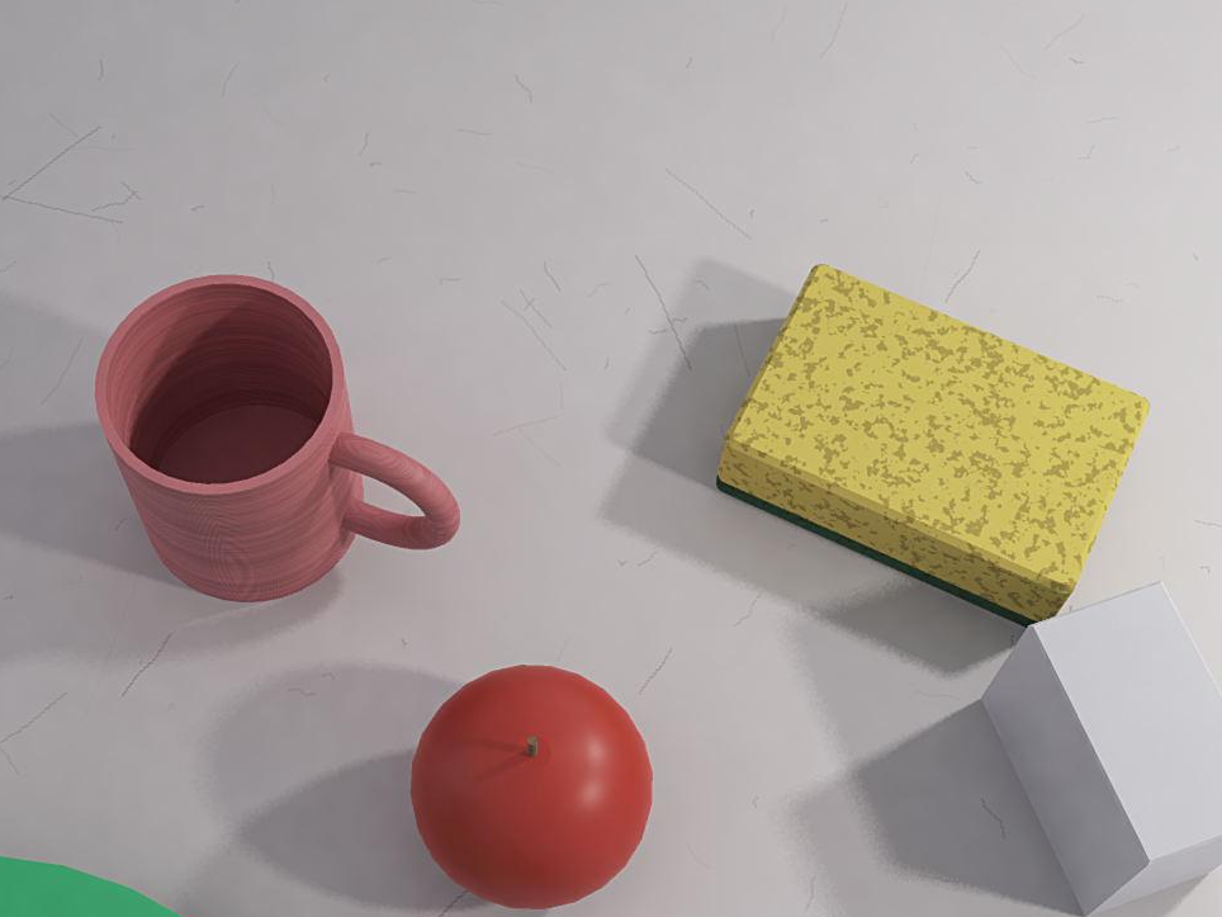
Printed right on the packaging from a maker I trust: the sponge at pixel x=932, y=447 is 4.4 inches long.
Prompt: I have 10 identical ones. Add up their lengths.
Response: 44 inches

